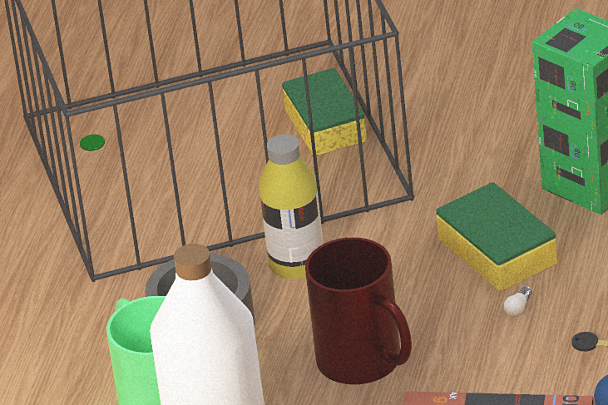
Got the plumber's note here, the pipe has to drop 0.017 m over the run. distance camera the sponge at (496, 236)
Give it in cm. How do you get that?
Actual span ≈ 7.7 cm
Opposite edges: (470, 266), (522, 206)
Span in pixels = sqrt((522 - 470)^2 + (266 - 206)^2) = 79 px
Focal length ≈ 4020 px
Depth = focal length * actual span / span in pixels = 4020 * 7.7 / 79 = 391.8 cm
